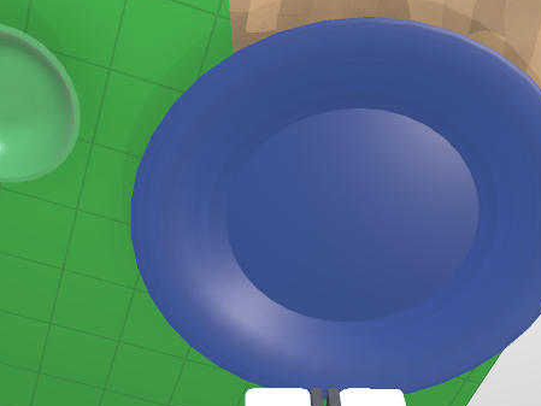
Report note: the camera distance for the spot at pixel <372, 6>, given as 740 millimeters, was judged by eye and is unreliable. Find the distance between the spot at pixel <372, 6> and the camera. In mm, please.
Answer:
378 millimeters
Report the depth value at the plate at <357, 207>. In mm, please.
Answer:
435 millimeters
